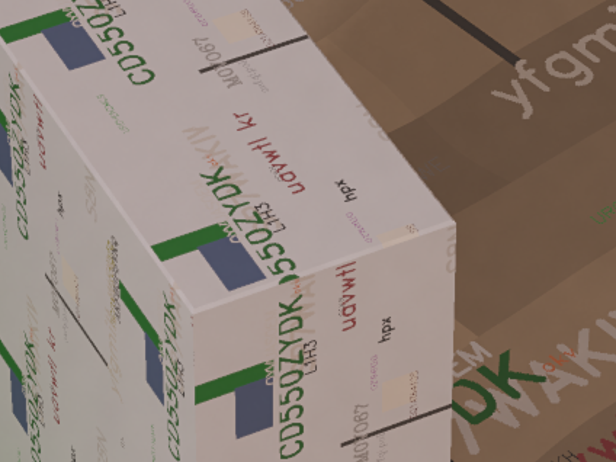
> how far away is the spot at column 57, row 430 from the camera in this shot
1.156 m
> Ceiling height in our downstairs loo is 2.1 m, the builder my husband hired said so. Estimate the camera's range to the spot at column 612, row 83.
1.402 m
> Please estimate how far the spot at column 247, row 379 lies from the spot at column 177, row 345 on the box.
0.018 m
